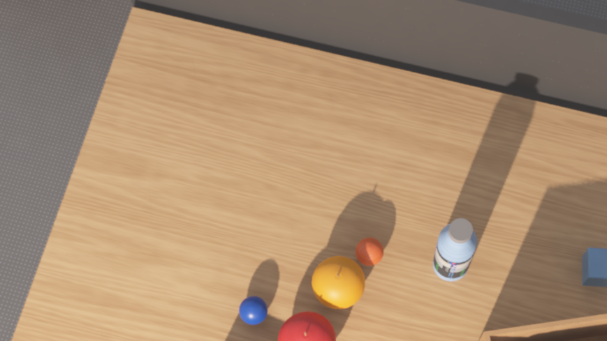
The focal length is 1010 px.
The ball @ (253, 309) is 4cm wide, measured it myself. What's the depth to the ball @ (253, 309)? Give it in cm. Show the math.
Actual size = 4.0 cm (as stated)
Edge pixels: (243, 320), (263, 300)
Size in the image = √((263 - 243)² + (320 - 300)²) = 28 px
Distance from the camera = focal length × actual size / size in the image = 1010 × 4.0 / 28 = 144.3 cm
